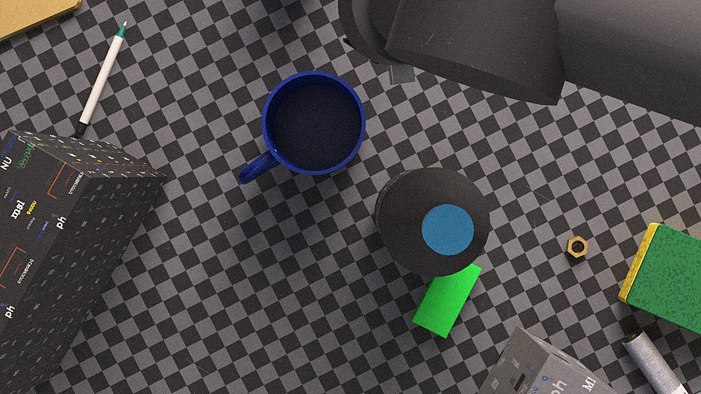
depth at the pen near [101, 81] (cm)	100
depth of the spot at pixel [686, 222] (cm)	101
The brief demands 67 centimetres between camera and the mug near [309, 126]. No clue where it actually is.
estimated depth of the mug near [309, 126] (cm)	101
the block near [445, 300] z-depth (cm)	100
